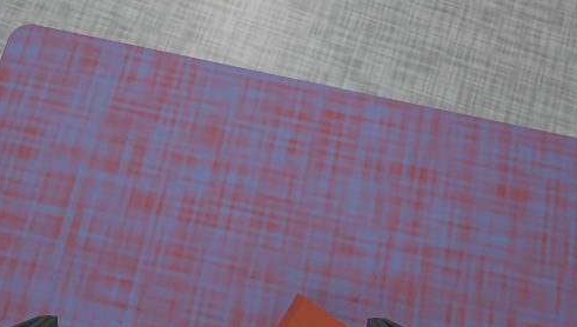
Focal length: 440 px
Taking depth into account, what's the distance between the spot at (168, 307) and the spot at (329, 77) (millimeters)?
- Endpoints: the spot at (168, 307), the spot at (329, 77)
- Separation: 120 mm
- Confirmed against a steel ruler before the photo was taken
120 mm
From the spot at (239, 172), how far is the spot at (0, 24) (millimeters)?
about 129 mm
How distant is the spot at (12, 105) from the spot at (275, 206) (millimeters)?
about 123 mm
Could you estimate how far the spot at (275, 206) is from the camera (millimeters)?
about 185 mm
